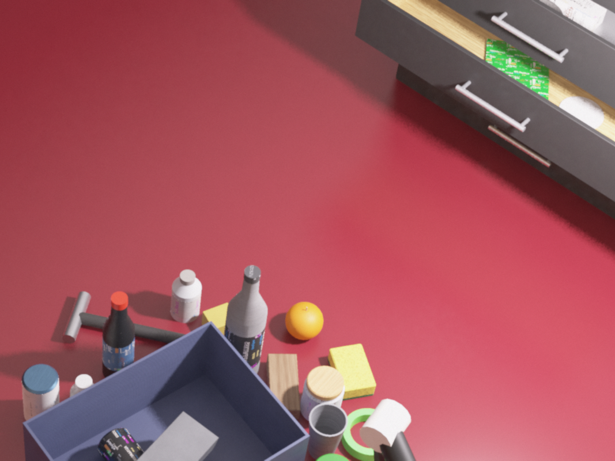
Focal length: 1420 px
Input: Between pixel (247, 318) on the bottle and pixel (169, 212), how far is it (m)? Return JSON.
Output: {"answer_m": 0.49}
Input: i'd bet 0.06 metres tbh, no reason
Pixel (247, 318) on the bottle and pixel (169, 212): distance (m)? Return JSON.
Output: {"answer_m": 0.49}
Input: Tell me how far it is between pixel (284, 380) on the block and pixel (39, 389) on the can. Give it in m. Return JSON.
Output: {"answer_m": 0.47}
